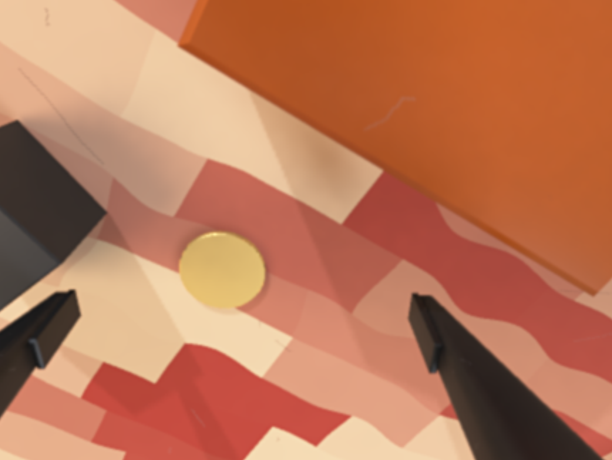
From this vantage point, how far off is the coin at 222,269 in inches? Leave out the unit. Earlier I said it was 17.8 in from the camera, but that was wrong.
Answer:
5.2
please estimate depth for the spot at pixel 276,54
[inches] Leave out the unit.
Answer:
2.5
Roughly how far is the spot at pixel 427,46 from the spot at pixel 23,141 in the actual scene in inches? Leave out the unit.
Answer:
3.8
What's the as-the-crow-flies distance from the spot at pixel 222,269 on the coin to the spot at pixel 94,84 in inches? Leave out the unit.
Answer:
2.2
